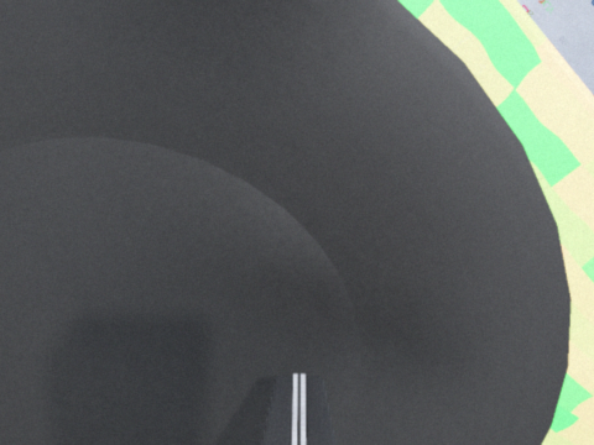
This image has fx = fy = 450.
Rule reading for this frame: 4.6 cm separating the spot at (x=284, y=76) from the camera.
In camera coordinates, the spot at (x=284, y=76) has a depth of 4.6 cm.
